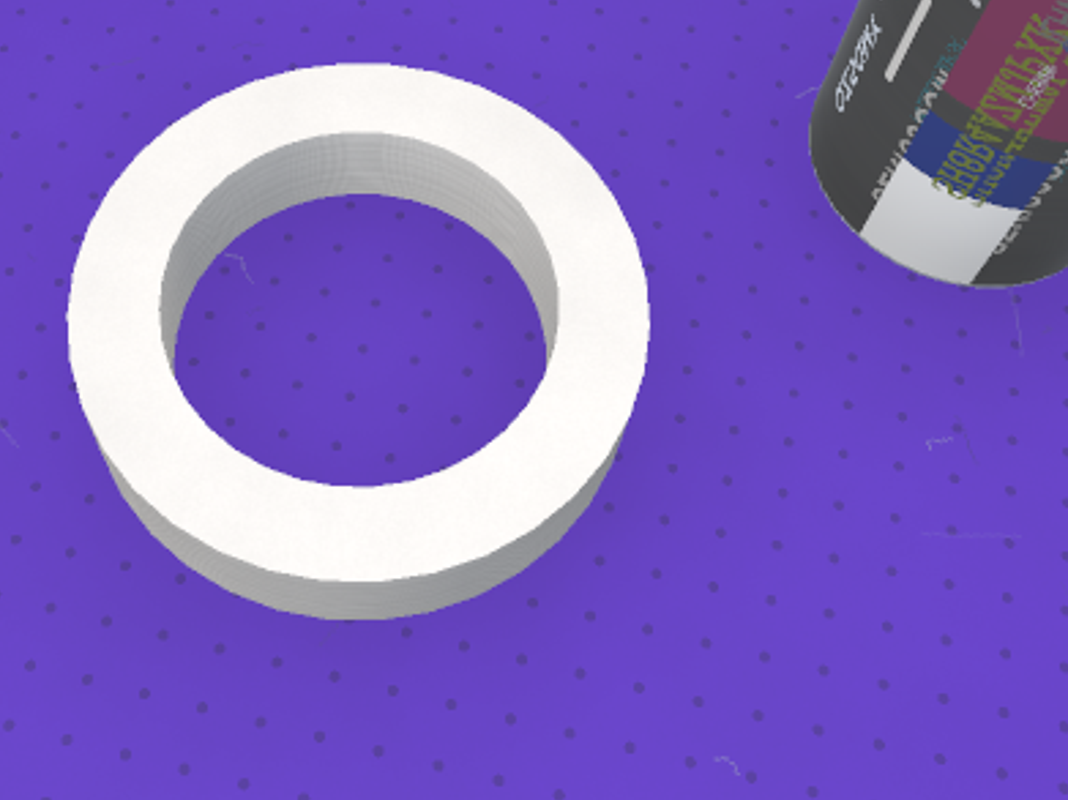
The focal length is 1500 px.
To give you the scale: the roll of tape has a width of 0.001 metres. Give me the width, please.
About 0.109 metres, going by the photo. Is 0.001 metres a typo?
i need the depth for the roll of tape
0.311 metres
